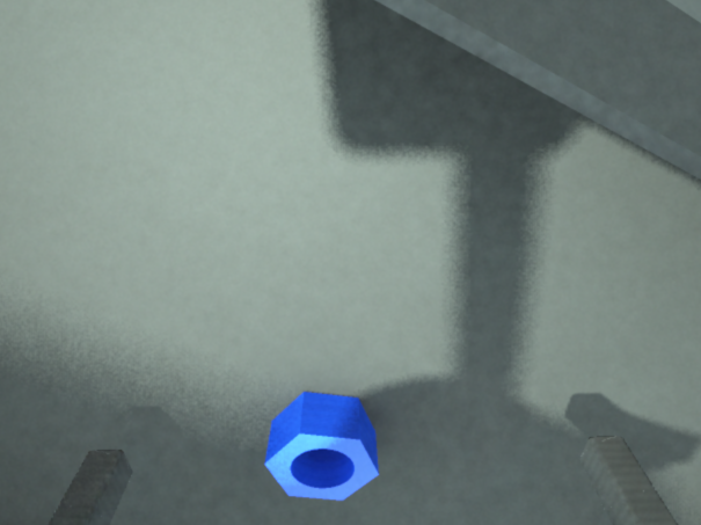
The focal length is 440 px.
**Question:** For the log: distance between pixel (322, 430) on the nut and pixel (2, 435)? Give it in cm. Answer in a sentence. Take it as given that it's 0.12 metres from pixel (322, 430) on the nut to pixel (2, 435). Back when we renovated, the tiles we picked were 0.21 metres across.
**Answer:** In the real scene, pixel (322, 430) on the nut and pixel (2, 435) are separated by 12 cm, point to point.

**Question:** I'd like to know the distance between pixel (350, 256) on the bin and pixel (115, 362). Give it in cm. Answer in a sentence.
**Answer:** Taking depth into account, pixel (350, 256) on the bin and pixel (115, 362) are 8.6 cm apart.

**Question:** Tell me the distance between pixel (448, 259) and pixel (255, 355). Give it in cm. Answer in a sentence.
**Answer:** Measured point to point, pixel (448, 259) and pixel (255, 355) are 6.9 cm apart.

